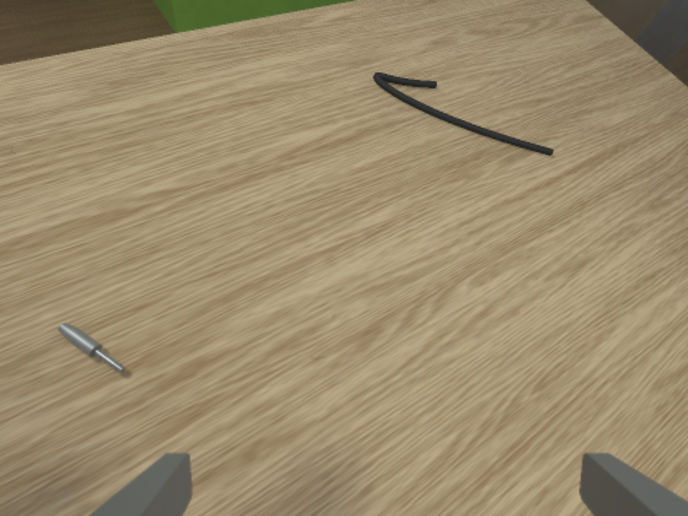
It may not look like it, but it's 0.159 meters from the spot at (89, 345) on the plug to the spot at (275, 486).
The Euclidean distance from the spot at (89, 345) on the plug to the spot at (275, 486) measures 0.159 meters.
